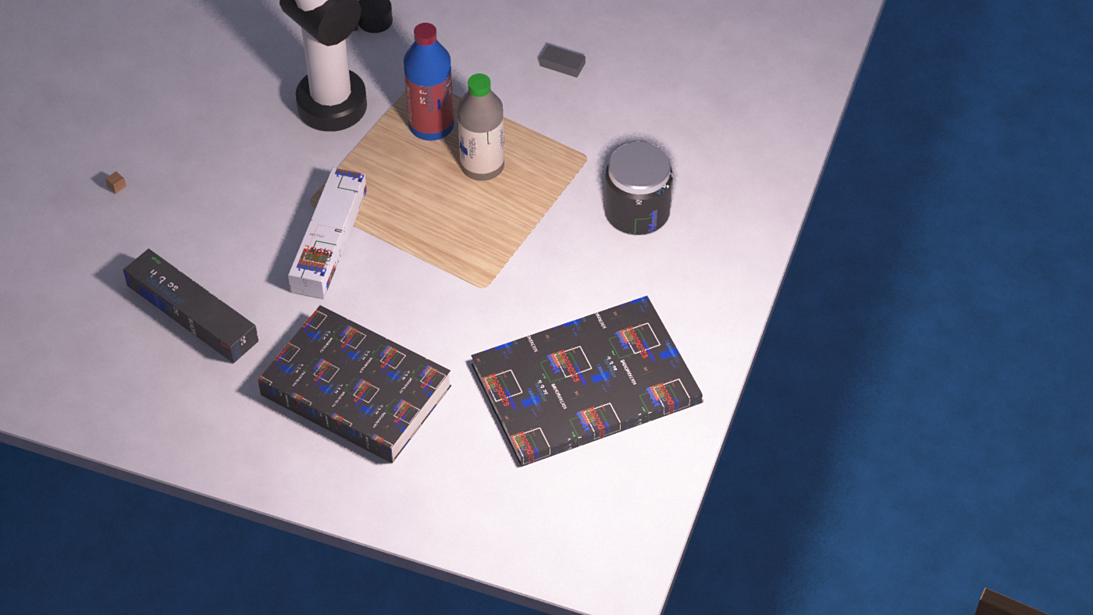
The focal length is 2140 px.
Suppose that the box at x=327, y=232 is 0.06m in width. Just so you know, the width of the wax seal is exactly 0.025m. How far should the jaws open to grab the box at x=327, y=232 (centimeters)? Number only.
6
